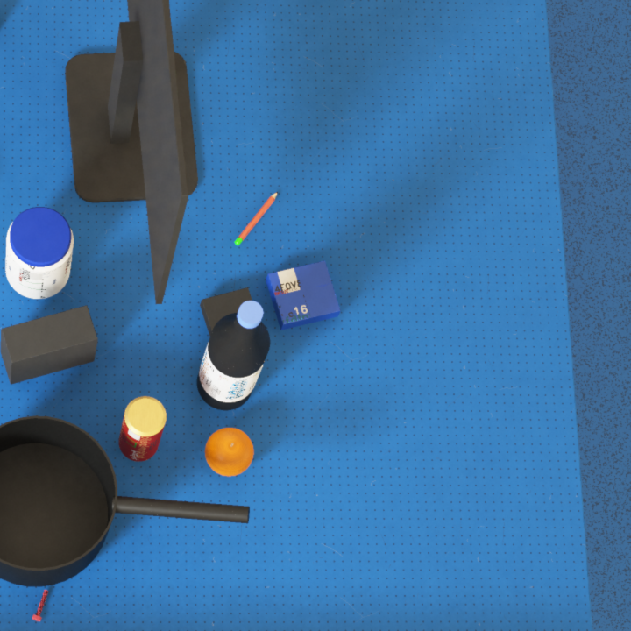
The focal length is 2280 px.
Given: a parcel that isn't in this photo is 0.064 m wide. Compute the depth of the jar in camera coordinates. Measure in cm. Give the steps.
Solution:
Actual size ≈ 8.4 cm
Opposite edges: (6, 251), (70, 254)
Apparent size = sqrt((70 - 6)^2 + (254 - 251)^2) = 64 px
Distance from the camera = focal length * actual size / apparent size = 2280 * 8.4 / 64 = 299.2 cm
